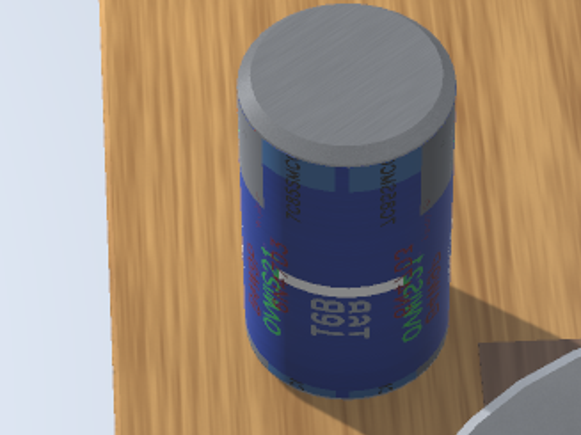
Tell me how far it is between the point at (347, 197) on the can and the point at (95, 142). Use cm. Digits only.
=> 136.7
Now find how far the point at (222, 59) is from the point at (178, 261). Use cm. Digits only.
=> 9.2
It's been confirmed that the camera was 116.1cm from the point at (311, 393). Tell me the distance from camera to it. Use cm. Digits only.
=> 116.1
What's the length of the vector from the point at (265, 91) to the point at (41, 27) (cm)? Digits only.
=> 145.1
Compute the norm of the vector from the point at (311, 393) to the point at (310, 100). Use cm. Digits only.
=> 12
